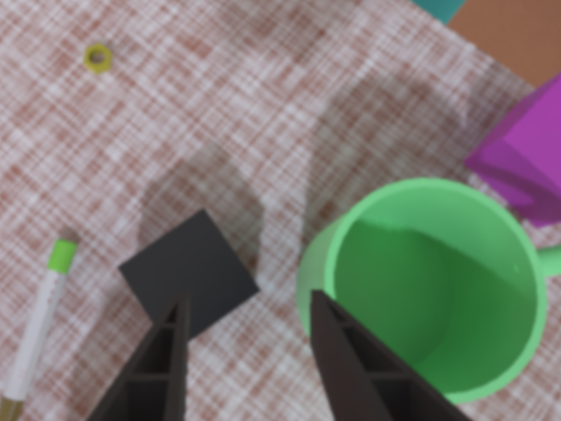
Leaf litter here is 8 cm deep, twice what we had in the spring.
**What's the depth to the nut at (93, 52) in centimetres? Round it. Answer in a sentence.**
The depth of the nut at (93, 52) is 30 cm.

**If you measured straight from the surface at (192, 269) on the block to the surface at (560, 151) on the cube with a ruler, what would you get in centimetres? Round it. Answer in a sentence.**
The segment joining the surface at (192, 269) on the block and the surface at (560, 151) on the cube has a length of 16 cm.

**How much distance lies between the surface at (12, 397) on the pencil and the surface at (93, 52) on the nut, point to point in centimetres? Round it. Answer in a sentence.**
Between the surface at (12, 397) on the pencil and the surface at (93, 52) on the nut, the distance is 16 cm.

